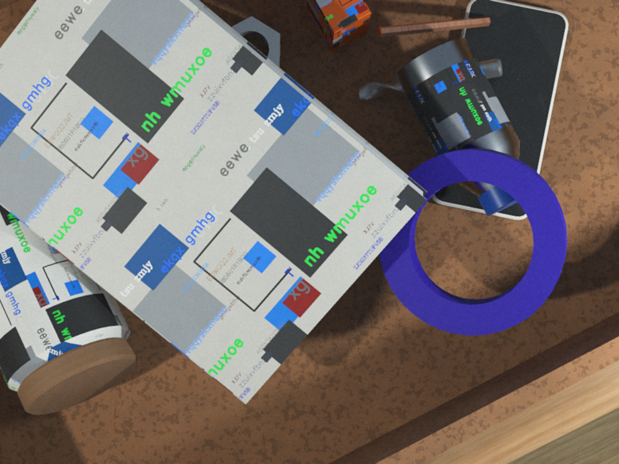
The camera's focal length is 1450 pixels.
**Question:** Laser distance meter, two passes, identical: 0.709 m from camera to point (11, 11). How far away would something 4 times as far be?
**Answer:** 2.836 m

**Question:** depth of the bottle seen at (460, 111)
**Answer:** 0.652 m

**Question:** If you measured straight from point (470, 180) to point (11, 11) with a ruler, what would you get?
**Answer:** 0.244 m

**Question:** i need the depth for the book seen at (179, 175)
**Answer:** 0.618 m

